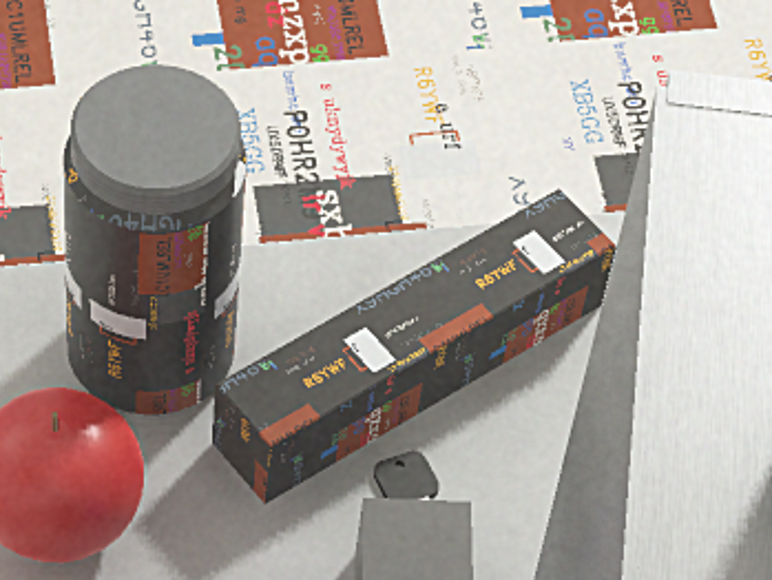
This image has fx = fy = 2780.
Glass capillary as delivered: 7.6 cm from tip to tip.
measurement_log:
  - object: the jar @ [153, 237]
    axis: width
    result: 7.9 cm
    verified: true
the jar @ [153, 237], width 7.9 cm
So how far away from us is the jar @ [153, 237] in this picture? 122.7 cm
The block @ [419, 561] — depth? 124.8 cm
